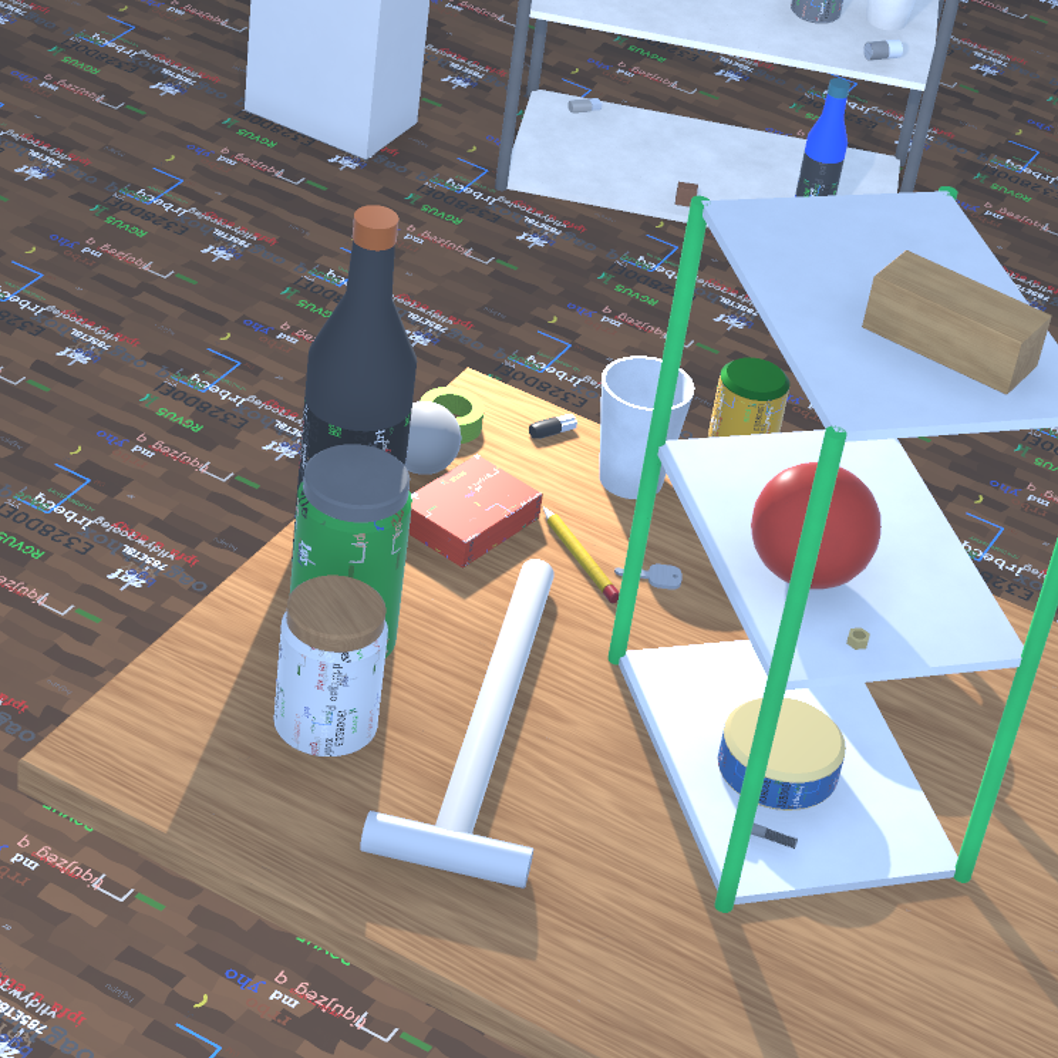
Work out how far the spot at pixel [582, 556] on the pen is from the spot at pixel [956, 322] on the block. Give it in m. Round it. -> 0.5m.
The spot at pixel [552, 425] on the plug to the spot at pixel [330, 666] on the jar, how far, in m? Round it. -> 0.4m.
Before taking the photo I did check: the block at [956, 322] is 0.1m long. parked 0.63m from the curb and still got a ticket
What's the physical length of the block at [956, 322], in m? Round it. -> 0.1m.
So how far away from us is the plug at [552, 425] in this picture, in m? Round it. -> 2m.
